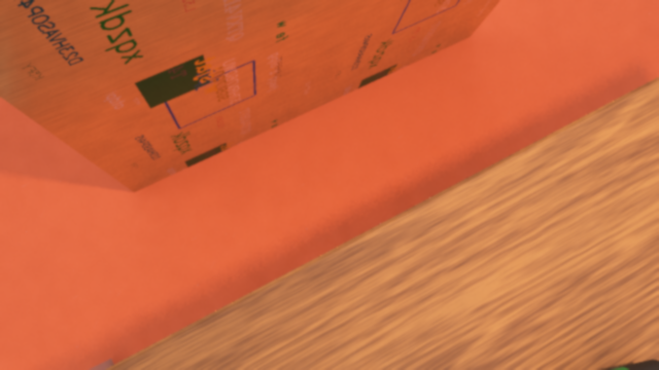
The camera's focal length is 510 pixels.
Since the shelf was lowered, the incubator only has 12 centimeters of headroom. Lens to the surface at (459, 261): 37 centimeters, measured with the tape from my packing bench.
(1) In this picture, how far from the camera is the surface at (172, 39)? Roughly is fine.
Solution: It's 64 centimeters away.
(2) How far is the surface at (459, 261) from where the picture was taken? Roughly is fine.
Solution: The depth is 37 centimeters.
